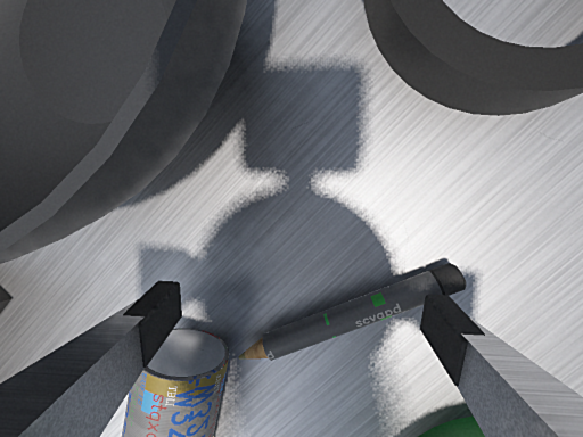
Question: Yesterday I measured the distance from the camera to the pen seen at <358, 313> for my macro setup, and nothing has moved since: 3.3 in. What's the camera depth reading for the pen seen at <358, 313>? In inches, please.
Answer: 3.3 in

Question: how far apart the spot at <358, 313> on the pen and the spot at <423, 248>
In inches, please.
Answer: 1.1 in

